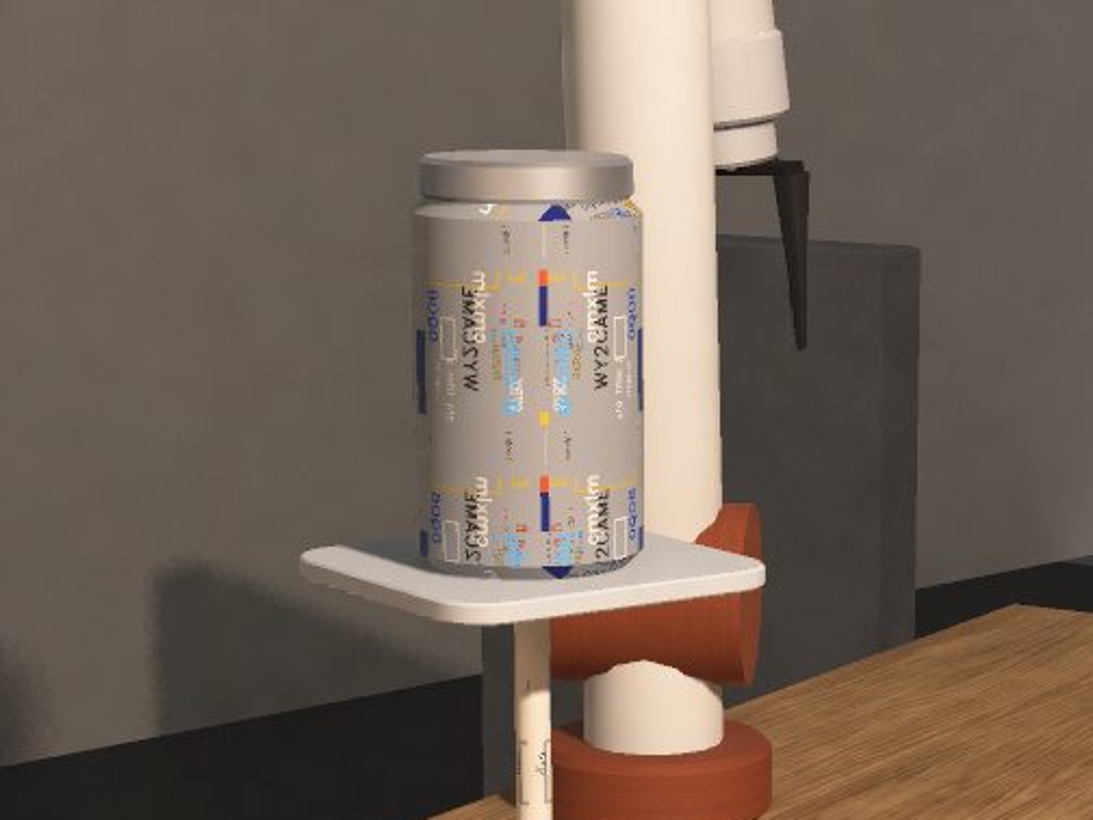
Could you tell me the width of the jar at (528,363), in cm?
8.2 cm.
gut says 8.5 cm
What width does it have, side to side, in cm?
8.2 cm.
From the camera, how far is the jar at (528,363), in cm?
114.3 cm.
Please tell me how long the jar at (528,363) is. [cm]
15.1 cm.
